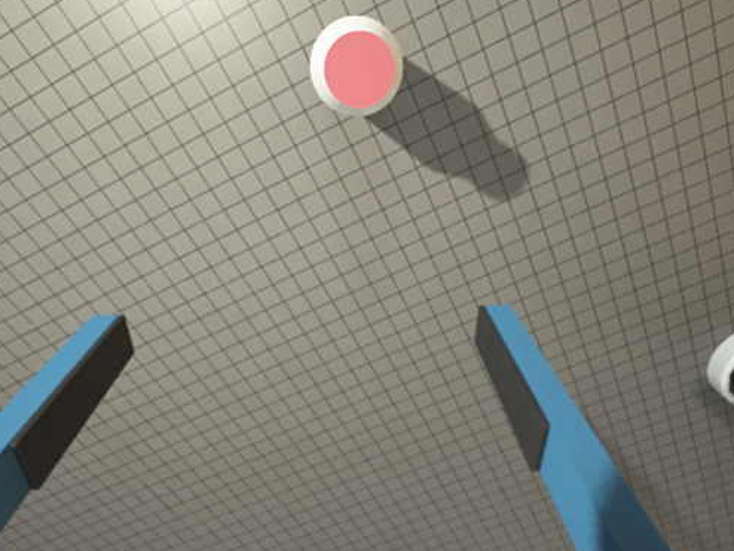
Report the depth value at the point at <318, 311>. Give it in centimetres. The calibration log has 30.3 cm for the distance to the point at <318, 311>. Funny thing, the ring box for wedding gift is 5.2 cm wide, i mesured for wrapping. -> 30.3 cm.
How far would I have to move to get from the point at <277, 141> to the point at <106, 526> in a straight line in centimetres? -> 37.4 cm.
